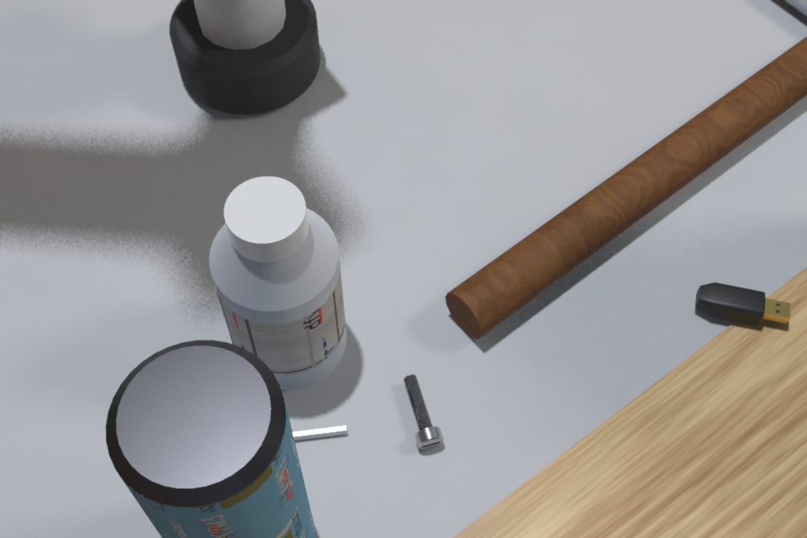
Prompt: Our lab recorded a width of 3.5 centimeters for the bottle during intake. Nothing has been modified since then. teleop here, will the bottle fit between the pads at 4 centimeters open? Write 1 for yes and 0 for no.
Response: 1

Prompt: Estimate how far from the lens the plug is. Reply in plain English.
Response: The camera is 32.7 centimeters from the plug.

